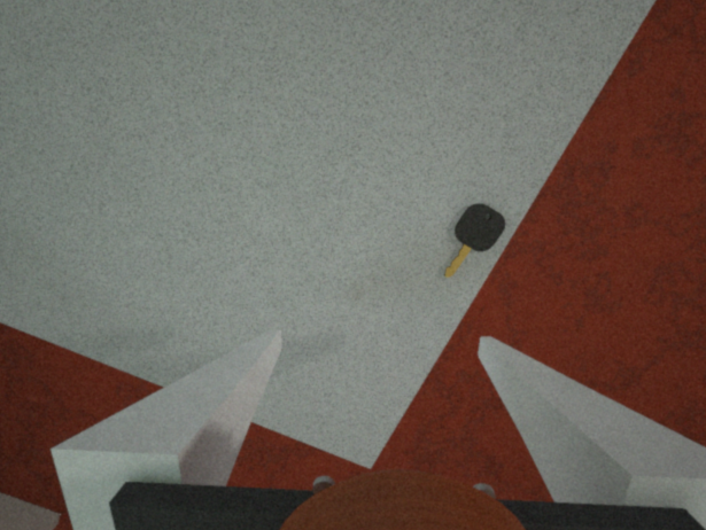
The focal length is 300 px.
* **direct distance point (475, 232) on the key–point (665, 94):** 1010 mm
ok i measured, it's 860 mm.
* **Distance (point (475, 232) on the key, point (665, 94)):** 860 mm
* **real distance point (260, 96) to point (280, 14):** 36 mm
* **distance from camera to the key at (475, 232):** 157 mm
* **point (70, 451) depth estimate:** 62 mm
